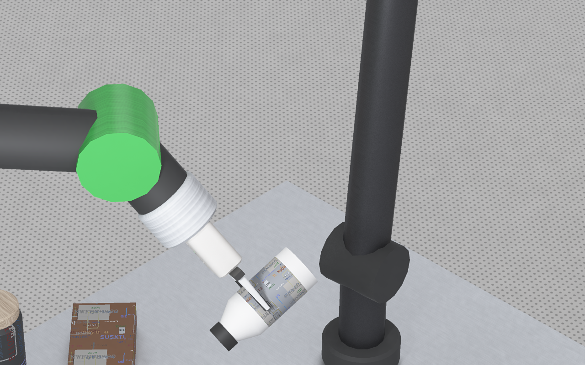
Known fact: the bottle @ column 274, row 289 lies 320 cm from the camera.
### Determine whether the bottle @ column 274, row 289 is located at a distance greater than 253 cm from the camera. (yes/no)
Yes.

